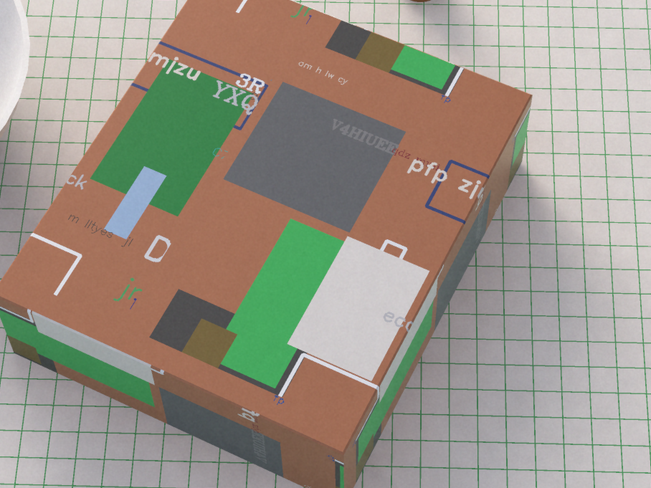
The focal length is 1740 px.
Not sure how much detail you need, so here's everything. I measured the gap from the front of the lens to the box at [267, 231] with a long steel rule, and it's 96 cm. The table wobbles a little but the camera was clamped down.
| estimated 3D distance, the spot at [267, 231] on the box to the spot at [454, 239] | 10 cm |
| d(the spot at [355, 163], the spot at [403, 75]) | 7 cm |
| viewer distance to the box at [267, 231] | 96 cm |
